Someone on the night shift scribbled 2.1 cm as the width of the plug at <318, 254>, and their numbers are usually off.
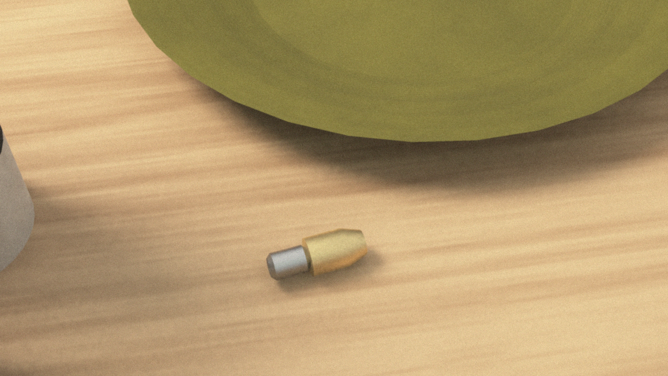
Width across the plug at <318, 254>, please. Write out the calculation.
Distance from the camera ≈ 30.3 cm
Edge pixels: (311, 235), (322, 273)
Apparent span = √((322 − 311)² + (273 − 235)²) = 40 px
Focal length ≈ 890 px
Physical span = distance from the camera × apparent span / focal length = 30.3 × 40 / 890 = 1.4 cm
